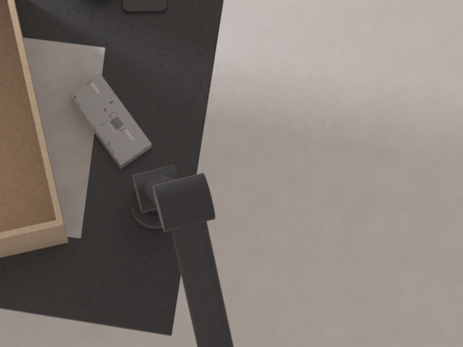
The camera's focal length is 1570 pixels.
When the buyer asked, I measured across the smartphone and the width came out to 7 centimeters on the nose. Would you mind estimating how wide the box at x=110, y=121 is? Approx. 6 centimeters
